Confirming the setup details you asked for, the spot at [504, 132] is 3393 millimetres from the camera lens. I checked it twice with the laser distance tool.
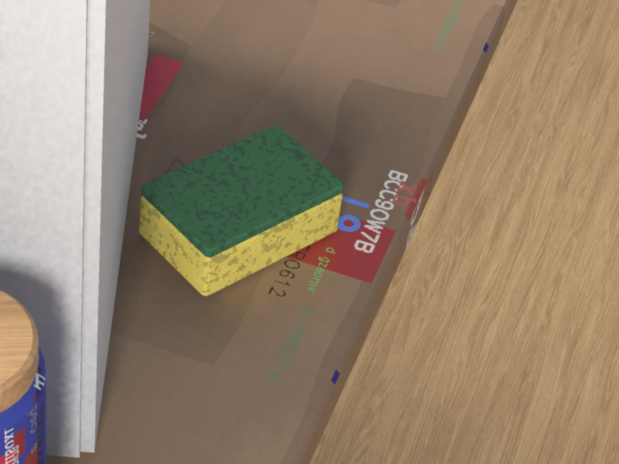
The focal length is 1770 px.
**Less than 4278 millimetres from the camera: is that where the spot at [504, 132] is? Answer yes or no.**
yes

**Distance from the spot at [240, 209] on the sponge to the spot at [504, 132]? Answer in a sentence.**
As the crow flies, the spot at [240, 209] on the sponge to the spot at [504, 132] is 2229 millimetres.

